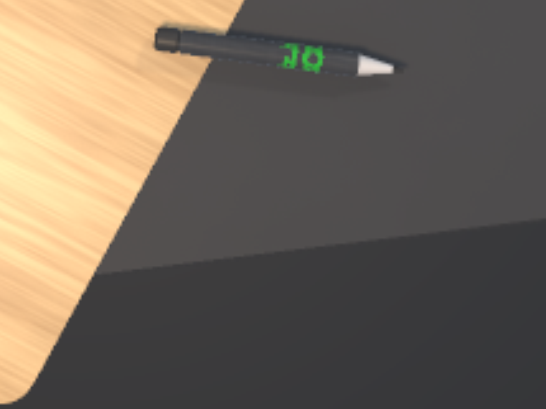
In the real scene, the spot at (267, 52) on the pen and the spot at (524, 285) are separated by 110 centimeters, point to point.
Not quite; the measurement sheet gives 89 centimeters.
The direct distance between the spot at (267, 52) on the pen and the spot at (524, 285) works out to 89 centimeters.
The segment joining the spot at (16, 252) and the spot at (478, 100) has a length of 14.7 centimeters.
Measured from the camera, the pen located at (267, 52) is 29.9 centimeters away.
